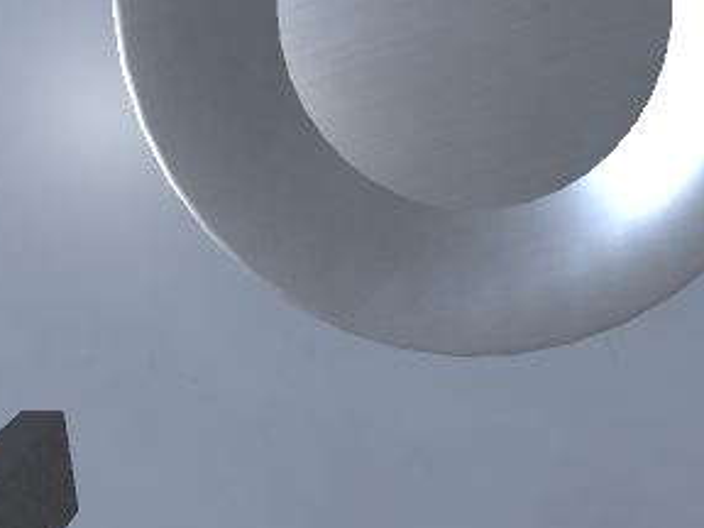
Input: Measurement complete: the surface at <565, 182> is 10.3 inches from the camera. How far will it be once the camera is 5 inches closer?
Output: 5.3 inches
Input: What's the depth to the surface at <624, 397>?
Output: Approx. 11 inches
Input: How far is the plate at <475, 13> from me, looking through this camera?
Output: Approx. 10 inches
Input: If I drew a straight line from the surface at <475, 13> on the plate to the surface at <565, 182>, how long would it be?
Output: Approx. 1.9 inches
